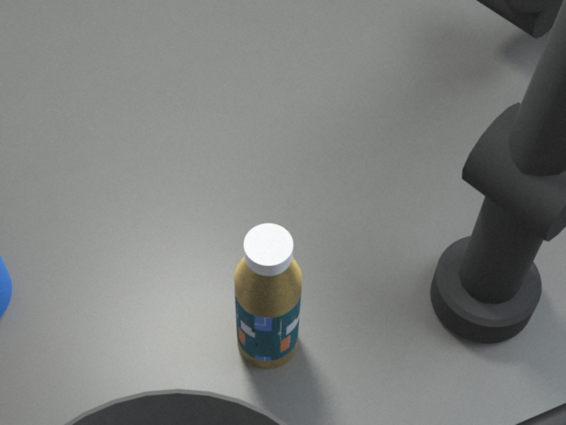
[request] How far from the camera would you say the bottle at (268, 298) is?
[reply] 57.9 centimeters
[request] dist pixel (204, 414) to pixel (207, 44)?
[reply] 36.7 centimeters
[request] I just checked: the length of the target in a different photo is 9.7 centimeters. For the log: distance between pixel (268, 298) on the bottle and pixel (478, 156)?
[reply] 15.7 centimeters
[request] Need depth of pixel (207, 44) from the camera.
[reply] 83.9 centimeters
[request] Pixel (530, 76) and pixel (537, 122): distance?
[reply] 33.7 centimeters
